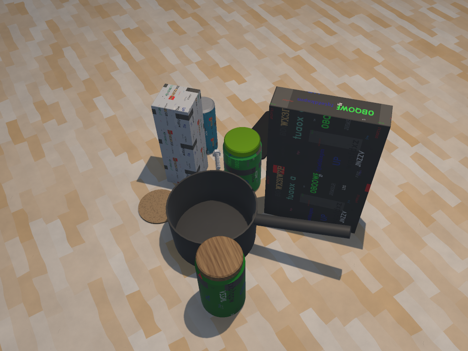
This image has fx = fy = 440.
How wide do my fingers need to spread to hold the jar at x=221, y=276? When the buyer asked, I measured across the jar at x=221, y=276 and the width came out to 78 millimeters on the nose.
78 millimeters
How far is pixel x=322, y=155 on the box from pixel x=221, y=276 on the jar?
Approximately 266 millimeters
